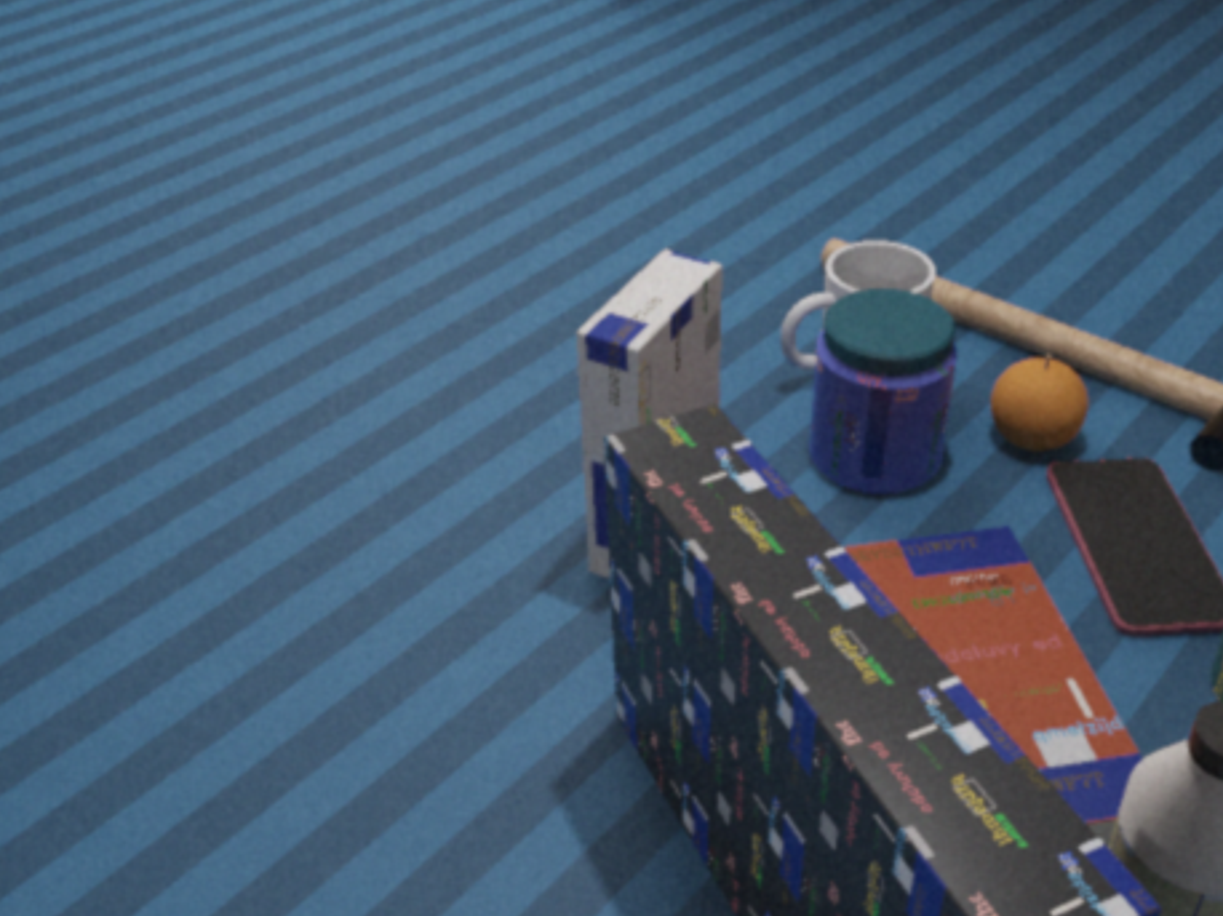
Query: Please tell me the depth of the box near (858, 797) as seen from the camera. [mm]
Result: 481 mm
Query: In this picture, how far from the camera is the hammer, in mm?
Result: 950 mm
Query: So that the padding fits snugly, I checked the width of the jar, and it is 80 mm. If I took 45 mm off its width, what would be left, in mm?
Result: 35 mm
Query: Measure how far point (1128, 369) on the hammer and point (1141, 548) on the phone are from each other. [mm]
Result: 173 mm
